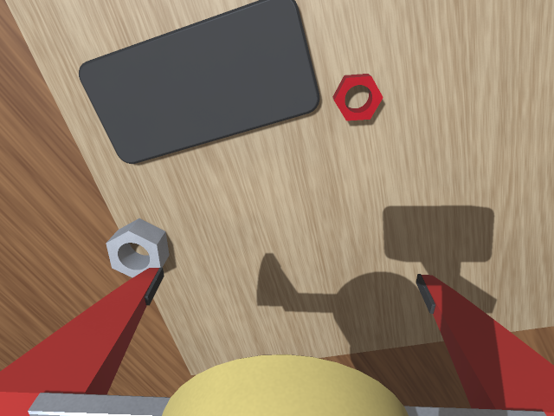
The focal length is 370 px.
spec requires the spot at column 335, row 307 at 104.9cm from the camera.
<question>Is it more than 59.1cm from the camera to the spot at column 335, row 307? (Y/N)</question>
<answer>N</answer>
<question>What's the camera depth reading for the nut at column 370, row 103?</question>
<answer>approximately 23.2cm</answer>
